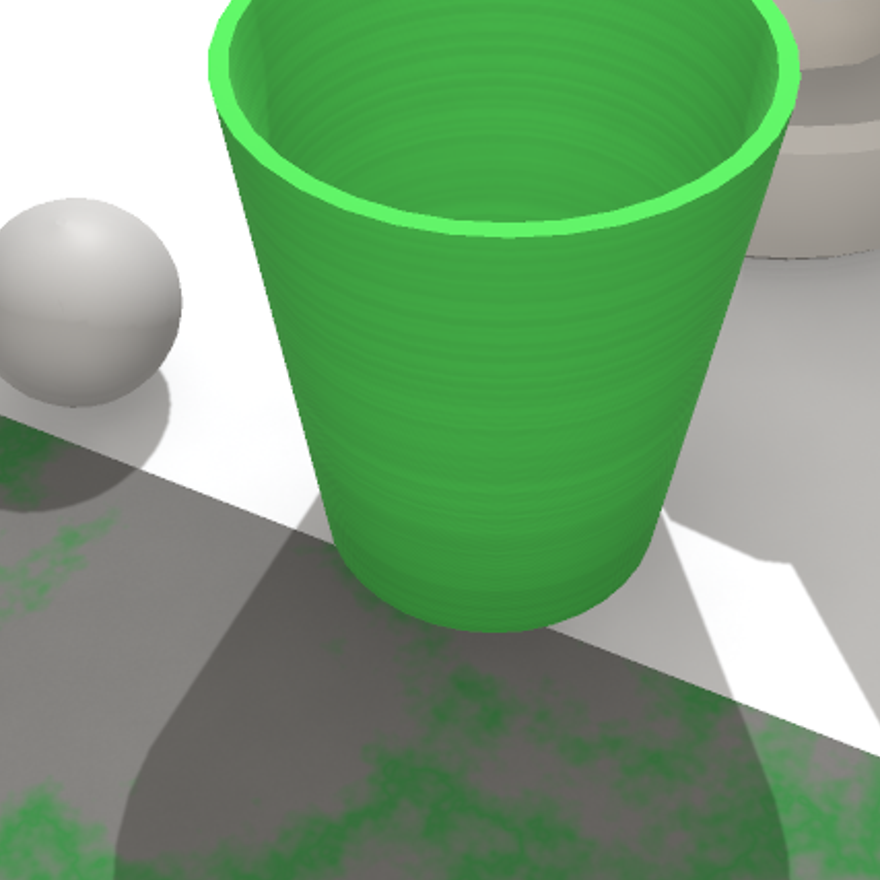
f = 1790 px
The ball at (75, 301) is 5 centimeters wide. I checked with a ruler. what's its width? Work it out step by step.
Real size = 5.0 cm (your figure)
So the width is 5.0 cm.
